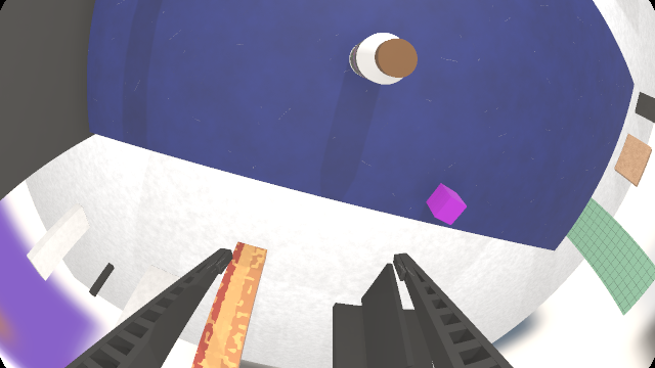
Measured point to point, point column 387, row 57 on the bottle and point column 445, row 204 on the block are 26.1 cm apart.
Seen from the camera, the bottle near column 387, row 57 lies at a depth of 14.3 cm.
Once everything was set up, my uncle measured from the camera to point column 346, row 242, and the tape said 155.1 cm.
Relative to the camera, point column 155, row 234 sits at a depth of 159.6 cm.
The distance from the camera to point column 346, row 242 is 155.1 cm.
